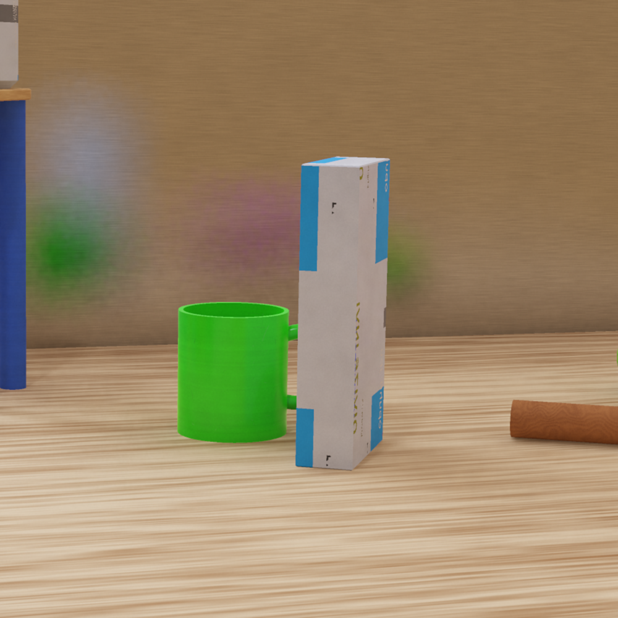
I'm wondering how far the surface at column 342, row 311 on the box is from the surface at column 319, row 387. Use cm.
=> 5 centimetres.
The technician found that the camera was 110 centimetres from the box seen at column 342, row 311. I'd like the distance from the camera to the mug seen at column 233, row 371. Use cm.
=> 118 centimetres.
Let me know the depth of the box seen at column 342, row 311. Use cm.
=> 110 centimetres.
